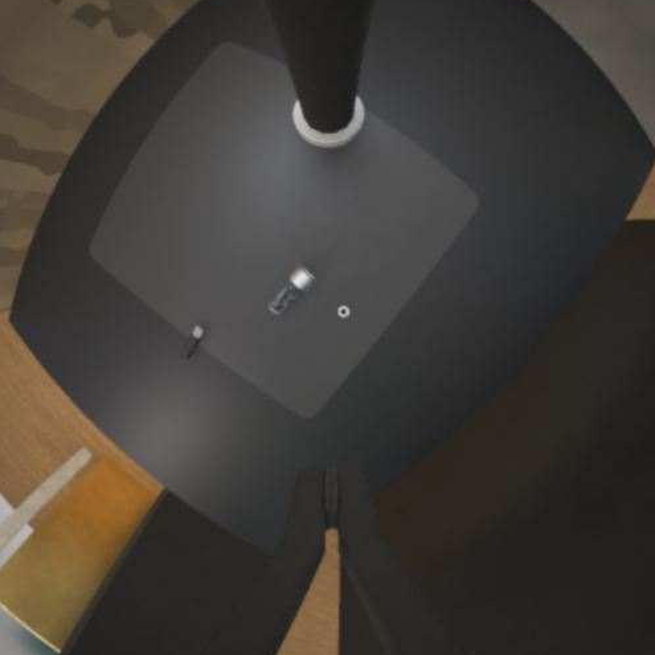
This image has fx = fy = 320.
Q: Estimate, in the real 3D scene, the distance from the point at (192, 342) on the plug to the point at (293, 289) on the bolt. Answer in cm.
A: 16.5 cm.
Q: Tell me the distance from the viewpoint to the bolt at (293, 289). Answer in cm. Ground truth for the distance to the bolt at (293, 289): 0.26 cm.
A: That 0.26 cm doesn't fit this picture. I'd estimate 38.7 cm.
